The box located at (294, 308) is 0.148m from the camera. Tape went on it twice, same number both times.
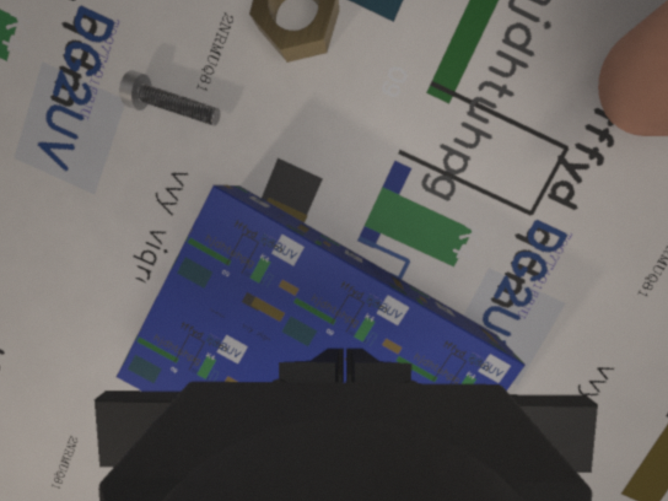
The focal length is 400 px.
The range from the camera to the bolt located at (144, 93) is 0.162m.
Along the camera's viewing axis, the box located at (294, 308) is 0.148m out.
